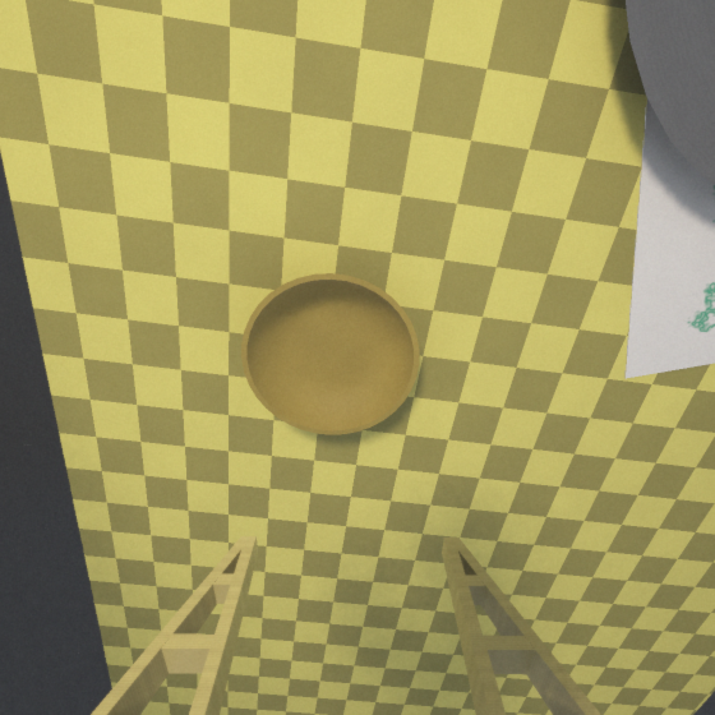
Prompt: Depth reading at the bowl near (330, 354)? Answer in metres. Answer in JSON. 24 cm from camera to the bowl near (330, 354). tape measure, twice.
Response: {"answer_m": 0.24}

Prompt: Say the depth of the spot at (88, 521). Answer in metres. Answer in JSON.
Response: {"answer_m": 0.301}

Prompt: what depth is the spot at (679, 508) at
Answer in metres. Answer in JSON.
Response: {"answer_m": 0.296}

